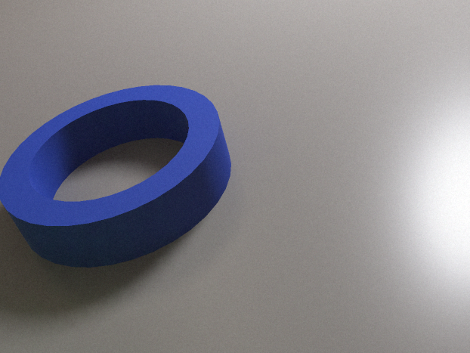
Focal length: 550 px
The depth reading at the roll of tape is 210 millimeters.
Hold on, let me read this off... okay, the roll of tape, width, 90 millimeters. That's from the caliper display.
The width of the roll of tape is 90 millimeters.
